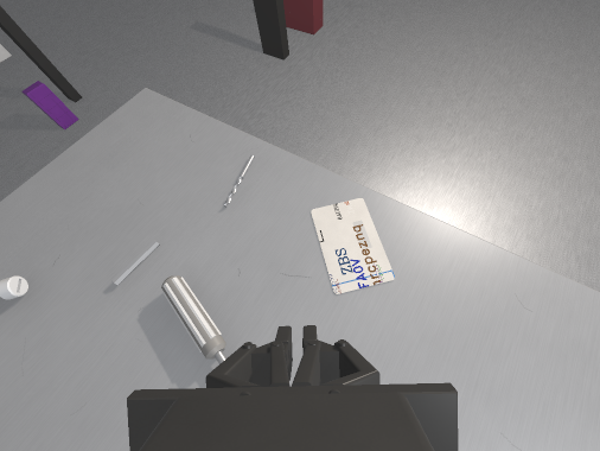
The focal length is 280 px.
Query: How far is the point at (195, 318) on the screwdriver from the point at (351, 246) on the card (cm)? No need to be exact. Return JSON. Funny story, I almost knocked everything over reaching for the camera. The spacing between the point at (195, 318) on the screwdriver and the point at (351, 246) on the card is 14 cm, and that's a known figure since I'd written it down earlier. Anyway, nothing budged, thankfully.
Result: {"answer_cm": 14}
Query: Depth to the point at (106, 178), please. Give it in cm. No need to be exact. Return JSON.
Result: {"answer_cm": 31}
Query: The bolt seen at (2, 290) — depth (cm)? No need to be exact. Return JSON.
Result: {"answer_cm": 24}
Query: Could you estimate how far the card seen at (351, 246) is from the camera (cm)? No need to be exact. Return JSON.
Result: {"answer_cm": 25}
